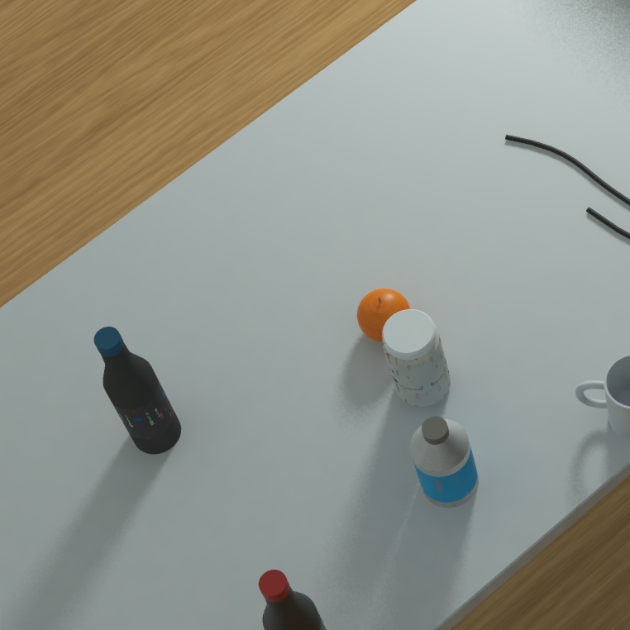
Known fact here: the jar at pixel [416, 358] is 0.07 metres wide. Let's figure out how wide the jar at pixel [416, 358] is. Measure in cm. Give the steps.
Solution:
True span = 7.0 cm (as stated)
No estimate is needed, so the answer is 7.0 cm.
